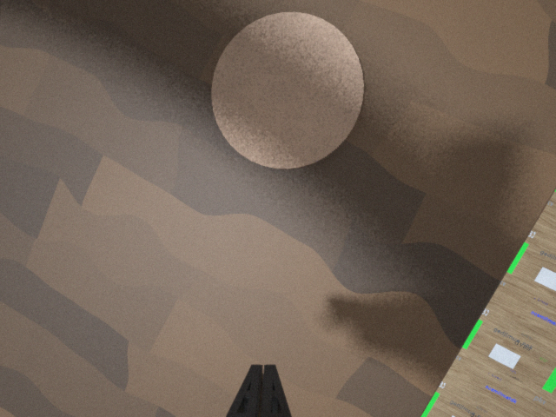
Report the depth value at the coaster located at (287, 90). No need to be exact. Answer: ~8 in
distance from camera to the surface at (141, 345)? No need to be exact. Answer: ~9 in
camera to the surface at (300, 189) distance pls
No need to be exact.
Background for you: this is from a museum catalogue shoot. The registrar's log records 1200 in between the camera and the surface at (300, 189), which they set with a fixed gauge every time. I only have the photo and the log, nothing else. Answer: Roughly 8 in. The 1200 in figure must have the wrong number or unit.
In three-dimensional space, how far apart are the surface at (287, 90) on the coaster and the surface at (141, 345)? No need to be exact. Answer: ~8 in
